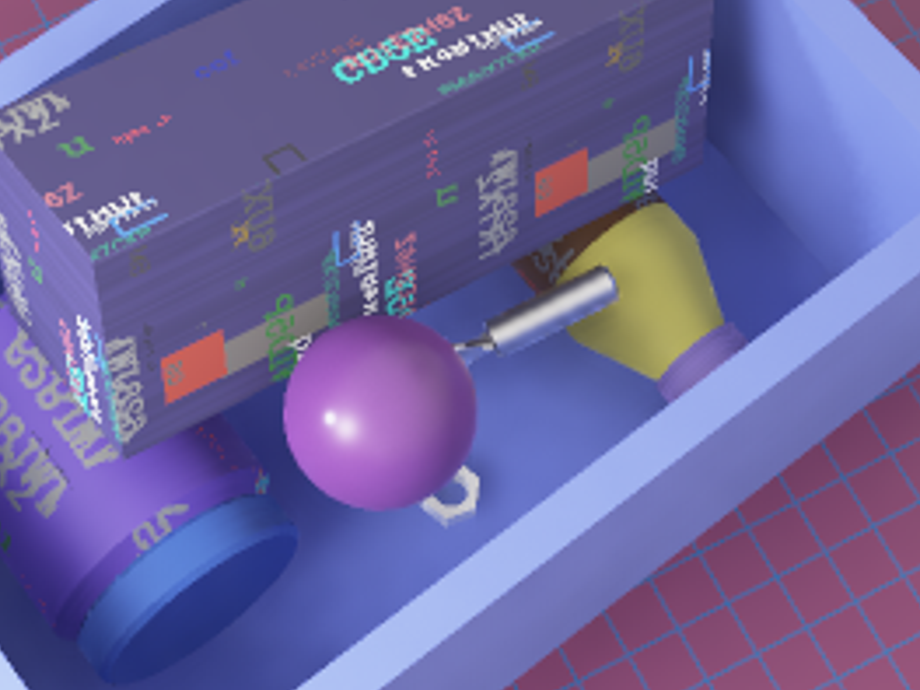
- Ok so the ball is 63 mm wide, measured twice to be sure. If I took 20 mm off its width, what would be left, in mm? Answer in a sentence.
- It works out to 43 mm.
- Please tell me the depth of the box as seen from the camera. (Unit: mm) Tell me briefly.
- 787 mm.
